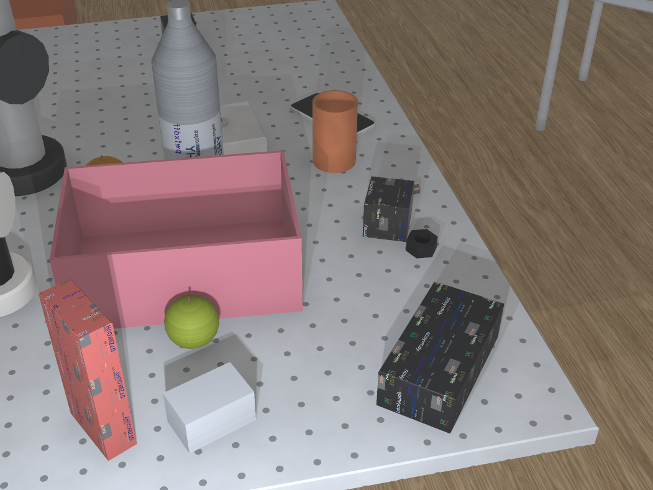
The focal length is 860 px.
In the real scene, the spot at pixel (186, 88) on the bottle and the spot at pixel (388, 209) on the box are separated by 320 mm, point to point.
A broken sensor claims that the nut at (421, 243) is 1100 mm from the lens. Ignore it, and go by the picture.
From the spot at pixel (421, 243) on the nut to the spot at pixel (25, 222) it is 582 mm.
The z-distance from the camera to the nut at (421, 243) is 1188 mm.
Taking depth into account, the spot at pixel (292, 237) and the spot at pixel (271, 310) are 118 mm apart.
